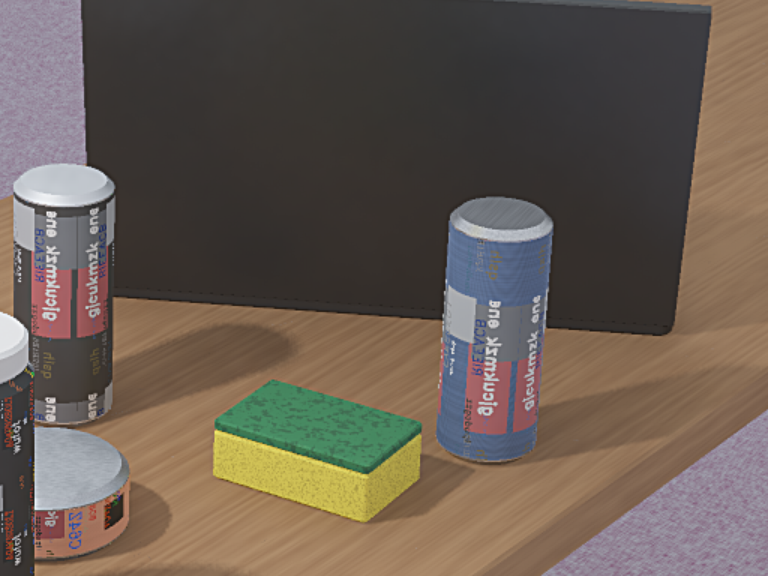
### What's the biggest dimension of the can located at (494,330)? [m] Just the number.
0.14

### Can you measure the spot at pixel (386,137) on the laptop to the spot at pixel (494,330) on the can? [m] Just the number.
0.18

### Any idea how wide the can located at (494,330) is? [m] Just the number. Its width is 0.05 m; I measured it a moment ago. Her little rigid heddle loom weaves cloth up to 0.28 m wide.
0.05

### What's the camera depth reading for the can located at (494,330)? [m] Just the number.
1.36

